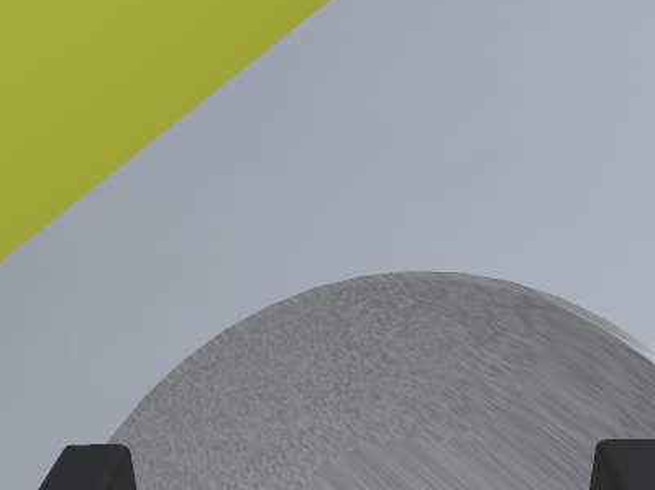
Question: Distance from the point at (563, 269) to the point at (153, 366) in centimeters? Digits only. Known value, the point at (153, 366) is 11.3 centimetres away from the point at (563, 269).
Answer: 11.3

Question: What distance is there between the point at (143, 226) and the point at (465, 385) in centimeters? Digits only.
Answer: 12.4

